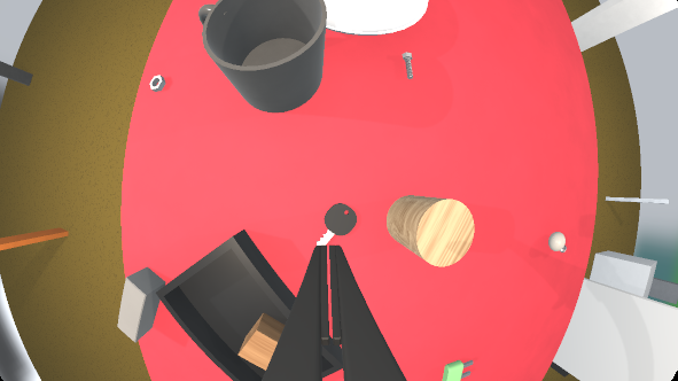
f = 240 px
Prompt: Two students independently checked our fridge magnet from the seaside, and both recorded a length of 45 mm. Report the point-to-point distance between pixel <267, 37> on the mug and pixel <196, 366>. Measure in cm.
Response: 38.1 centimetres

